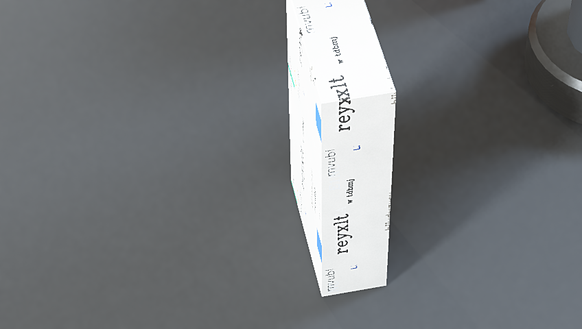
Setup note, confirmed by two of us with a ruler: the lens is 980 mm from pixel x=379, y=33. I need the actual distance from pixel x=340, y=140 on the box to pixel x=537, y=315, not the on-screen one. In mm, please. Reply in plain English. Straight line: 171 mm.
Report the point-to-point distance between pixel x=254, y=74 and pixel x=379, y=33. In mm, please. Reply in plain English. 90 mm
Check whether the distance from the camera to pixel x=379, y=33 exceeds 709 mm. yes
